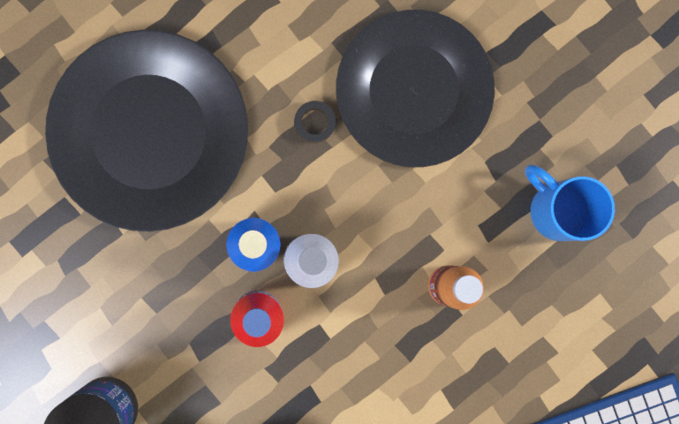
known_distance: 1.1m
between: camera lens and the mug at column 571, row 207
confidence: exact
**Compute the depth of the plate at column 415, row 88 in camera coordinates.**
1.09m

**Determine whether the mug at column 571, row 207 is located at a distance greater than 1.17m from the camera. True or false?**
false

